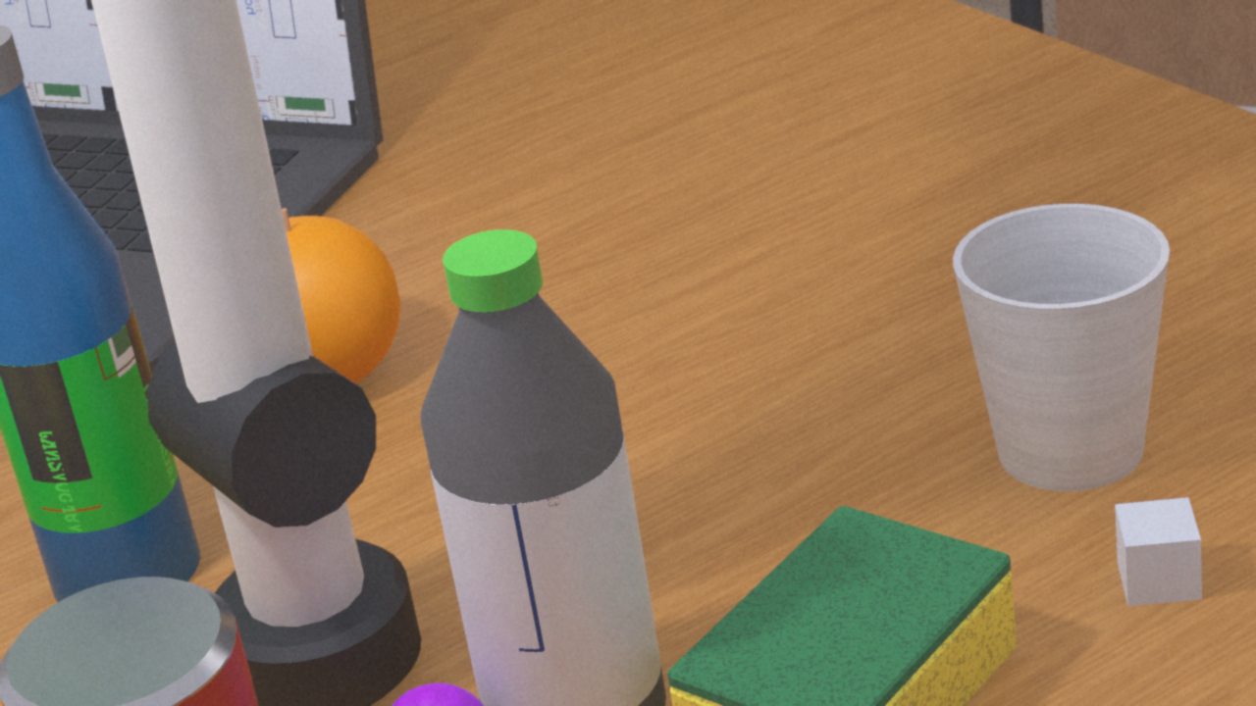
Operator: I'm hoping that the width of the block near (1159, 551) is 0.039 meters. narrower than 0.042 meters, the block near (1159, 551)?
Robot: yes
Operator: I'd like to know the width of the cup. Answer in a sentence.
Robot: It measures about 0.069 meters.
